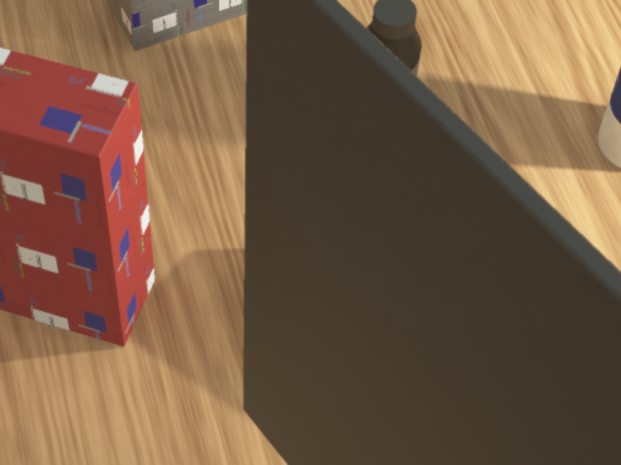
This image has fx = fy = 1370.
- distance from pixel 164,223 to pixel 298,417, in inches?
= 11
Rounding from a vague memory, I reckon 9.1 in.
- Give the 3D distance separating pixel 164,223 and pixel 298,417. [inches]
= 11
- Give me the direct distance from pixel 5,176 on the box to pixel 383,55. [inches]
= 14.7
